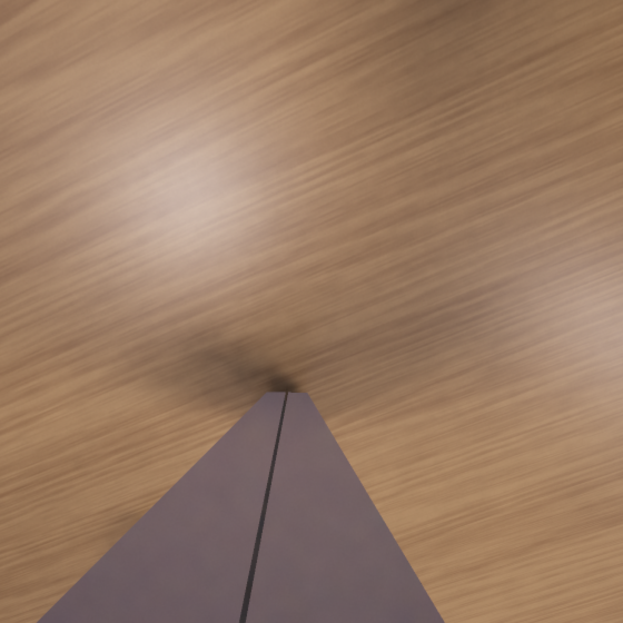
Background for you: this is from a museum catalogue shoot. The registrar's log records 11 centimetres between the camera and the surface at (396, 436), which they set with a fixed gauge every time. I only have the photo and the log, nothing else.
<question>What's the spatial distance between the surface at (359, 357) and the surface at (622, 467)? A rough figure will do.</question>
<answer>9 centimetres.</answer>
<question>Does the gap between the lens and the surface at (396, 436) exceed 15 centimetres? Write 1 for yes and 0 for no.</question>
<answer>0</answer>
